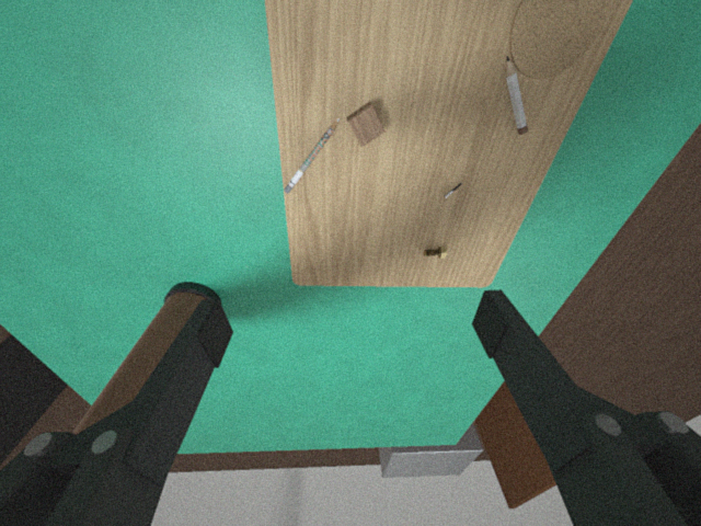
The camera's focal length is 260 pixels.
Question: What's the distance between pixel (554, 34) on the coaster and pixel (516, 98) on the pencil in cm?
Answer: ~6.1 centimeters.

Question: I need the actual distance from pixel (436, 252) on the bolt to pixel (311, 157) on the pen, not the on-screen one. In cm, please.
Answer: ~24 centimeters.

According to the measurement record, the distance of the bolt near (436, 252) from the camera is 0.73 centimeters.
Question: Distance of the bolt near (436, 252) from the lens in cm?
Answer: I think there's been a mix-up: it looks like 42.6 centimeters, not 0.73 centimeters.

